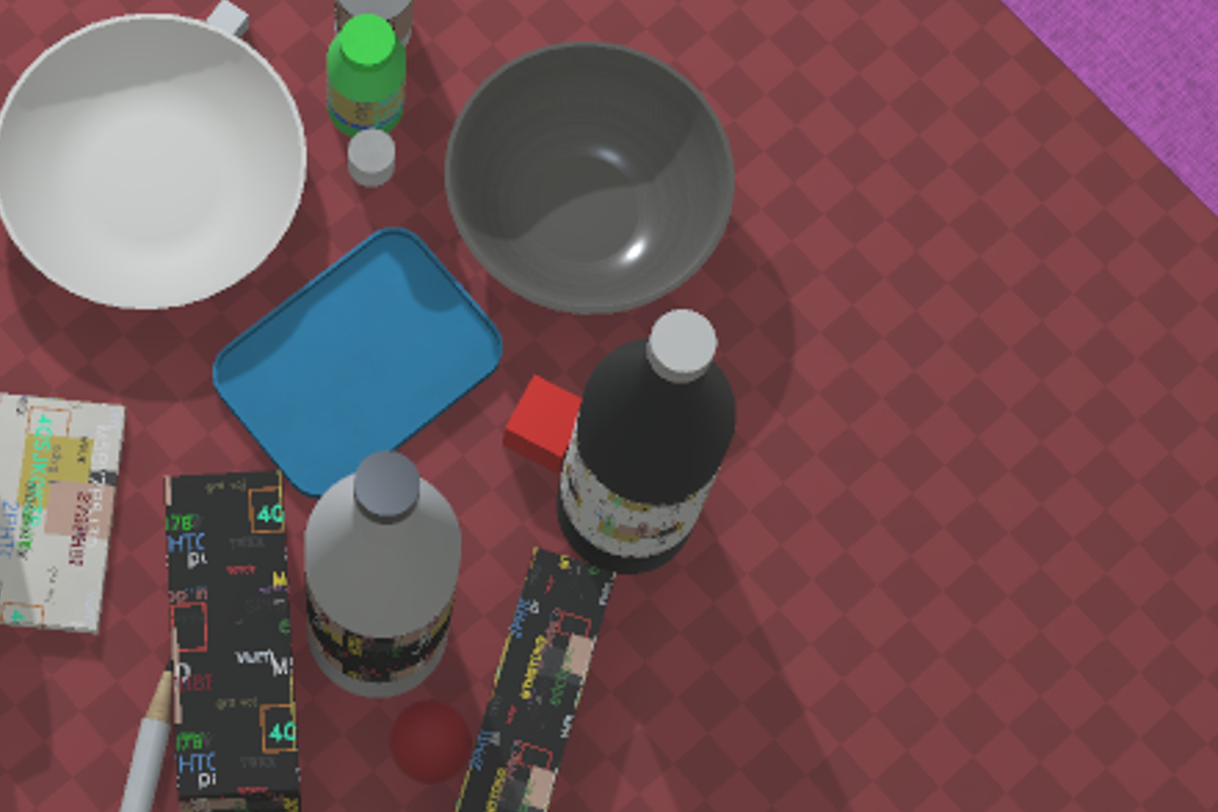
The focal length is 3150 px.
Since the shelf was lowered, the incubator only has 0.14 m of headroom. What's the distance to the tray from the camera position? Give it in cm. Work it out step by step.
Real size ≈ 14.3 cm
Edge pixels: (256, 439), (458, 285)
Apparent size = √((458 − 256)² + (439 − 285)²) = 254 px
Distance = focal length × real size ÷ apparent size = 3150 × 14.3 ÷ 254 = 177.3 cm
